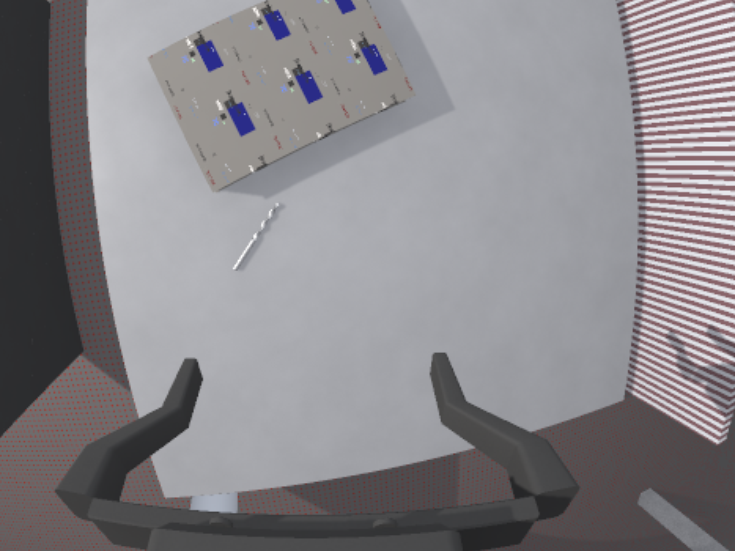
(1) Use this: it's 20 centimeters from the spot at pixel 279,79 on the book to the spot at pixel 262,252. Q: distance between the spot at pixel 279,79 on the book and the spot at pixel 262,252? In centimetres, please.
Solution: The stated value is 20 cm.
